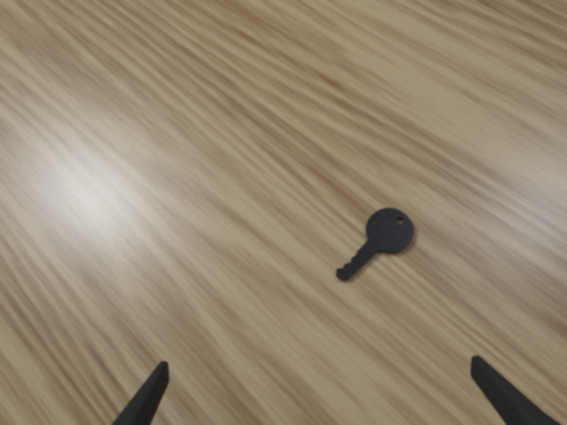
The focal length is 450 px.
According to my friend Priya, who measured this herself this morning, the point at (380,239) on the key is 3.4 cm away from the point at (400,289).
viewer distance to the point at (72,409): 28 cm
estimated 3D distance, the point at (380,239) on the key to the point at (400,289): 3.4 cm
